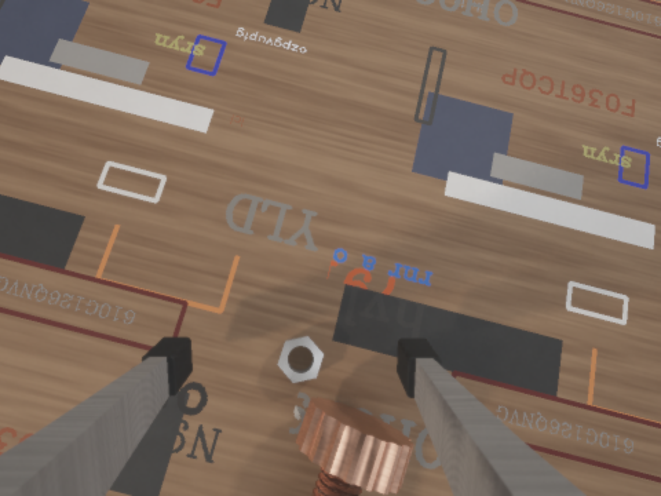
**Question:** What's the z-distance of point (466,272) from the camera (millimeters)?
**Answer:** 164

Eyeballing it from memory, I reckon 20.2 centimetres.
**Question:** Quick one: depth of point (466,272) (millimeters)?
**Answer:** 164

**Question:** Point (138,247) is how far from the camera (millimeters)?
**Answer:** 152

